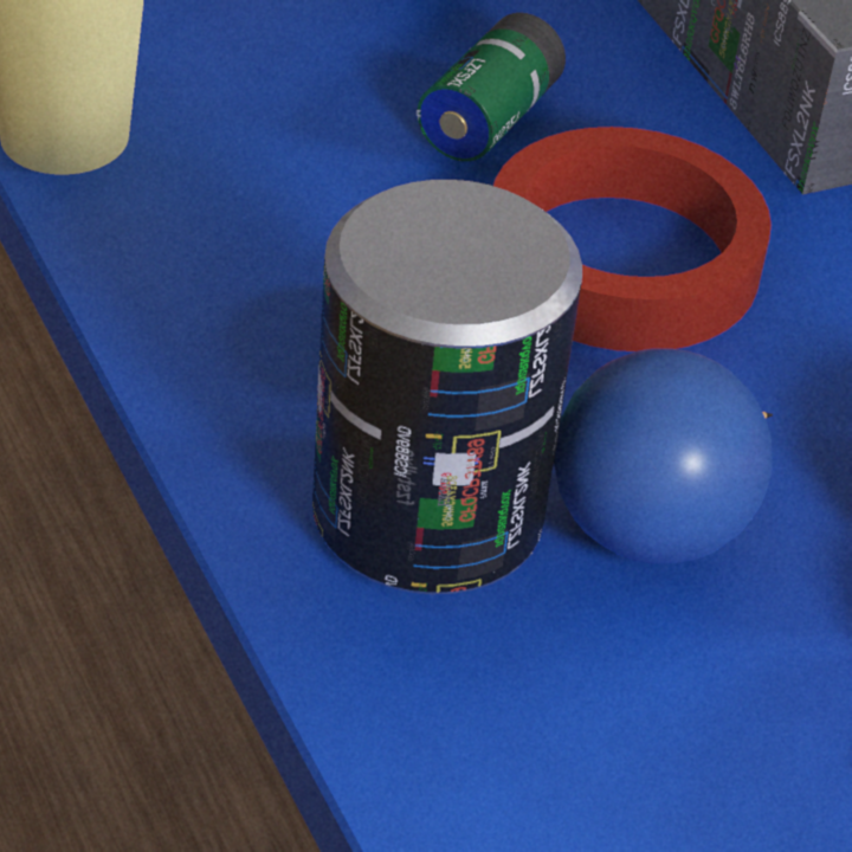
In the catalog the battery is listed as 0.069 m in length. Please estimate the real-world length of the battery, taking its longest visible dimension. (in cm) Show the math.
True span ≈ 6.9 cm (given)
Answer: 6.9 cm
